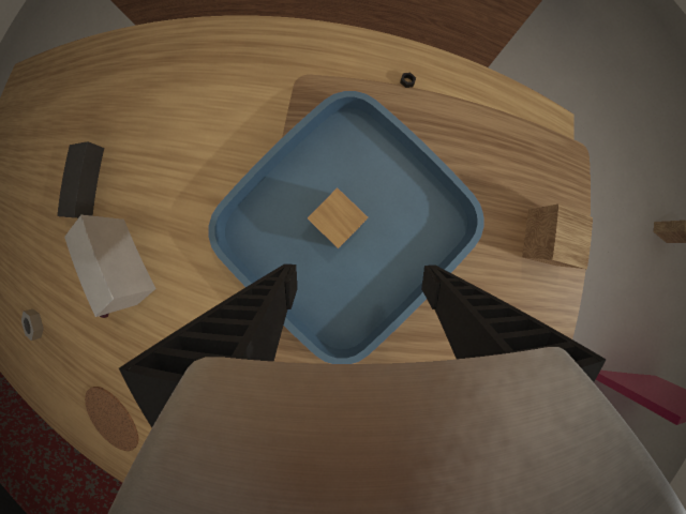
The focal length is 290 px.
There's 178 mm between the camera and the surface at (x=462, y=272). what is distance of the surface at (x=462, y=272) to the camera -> 178 mm
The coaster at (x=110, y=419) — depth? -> roughly 184 mm
